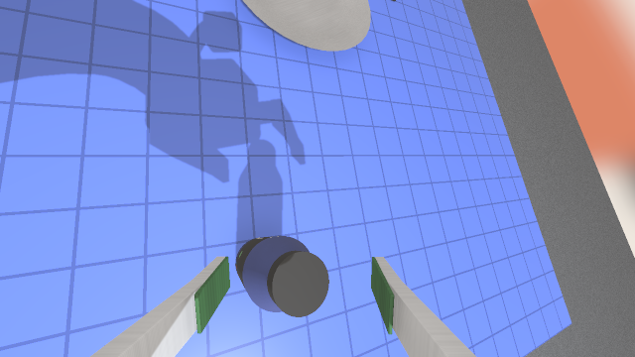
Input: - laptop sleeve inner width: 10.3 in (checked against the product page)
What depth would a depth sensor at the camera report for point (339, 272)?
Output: ~10.4 in.
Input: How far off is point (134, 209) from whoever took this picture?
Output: ~8 in.
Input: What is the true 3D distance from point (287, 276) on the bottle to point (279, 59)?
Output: ~11.5 in.
